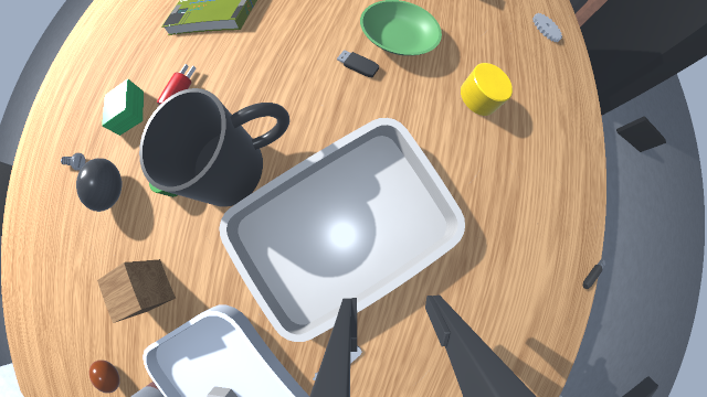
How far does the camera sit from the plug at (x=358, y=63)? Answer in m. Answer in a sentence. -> The z-distance from the camera to the plug at (x=358, y=63) is 0.235 m.
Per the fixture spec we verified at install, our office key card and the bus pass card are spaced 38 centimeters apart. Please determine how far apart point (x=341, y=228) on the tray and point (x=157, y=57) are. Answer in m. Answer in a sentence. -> The direct distance between point (x=341, y=228) on the tray and point (x=157, y=57) works out to 0.321 m.
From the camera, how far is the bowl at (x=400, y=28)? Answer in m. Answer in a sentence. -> The distance between the lens and the bowl at (x=400, y=28) is 0.249 m.
